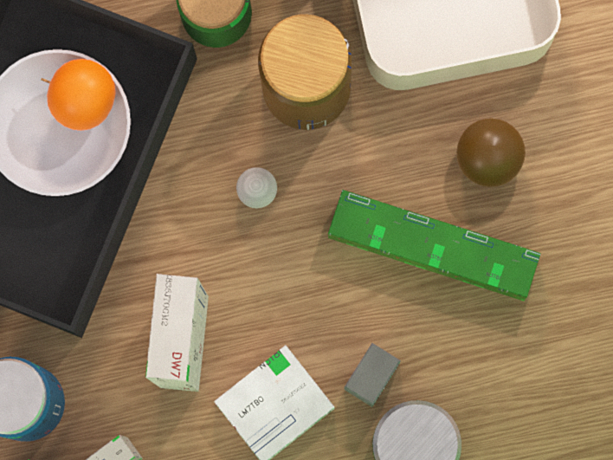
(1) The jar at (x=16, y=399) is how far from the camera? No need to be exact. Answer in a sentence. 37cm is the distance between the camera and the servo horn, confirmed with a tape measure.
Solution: In camera coordinates, the jar at (x=16, y=399) has a depth of 203cm.
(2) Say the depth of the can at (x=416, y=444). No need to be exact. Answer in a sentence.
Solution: The z-distance from the camera to the can at (x=416, y=444) is 212cm.
